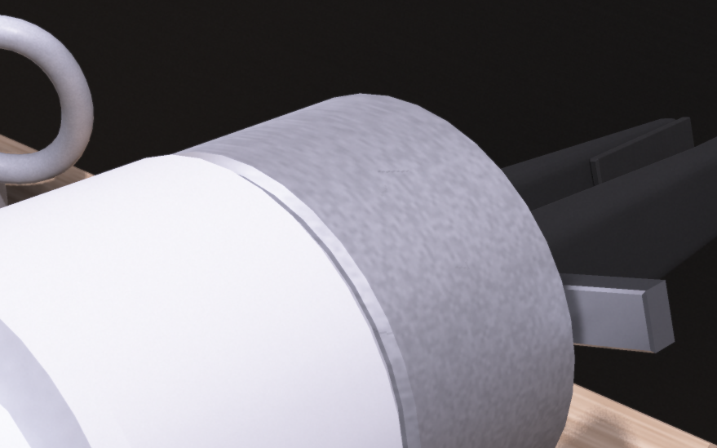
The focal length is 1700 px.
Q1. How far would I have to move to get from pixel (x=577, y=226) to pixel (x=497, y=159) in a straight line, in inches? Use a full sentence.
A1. Going straight from pixel (x=577, y=226) to pixel (x=497, y=159) covers 28.8 inches.

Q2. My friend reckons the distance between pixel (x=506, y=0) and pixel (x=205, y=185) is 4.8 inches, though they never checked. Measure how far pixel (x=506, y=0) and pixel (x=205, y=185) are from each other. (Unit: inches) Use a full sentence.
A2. Taking depth into account, pixel (x=506, y=0) and pixel (x=205, y=185) are 27.6 inches apart.

